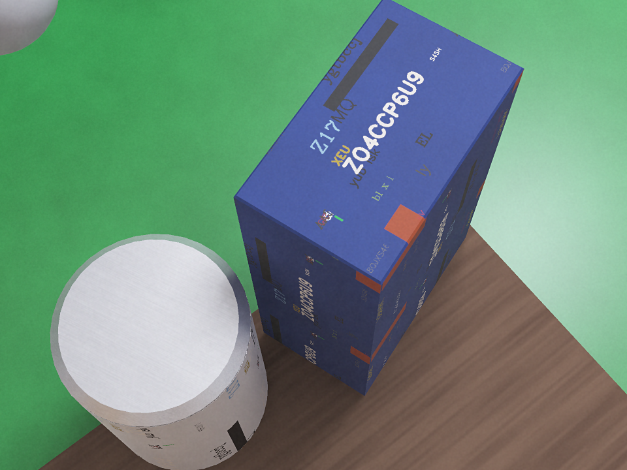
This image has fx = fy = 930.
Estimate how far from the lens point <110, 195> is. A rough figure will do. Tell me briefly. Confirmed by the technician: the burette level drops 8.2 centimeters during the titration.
Close to 48 centimeters.
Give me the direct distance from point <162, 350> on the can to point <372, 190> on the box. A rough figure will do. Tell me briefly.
It comes to 10 centimeters.
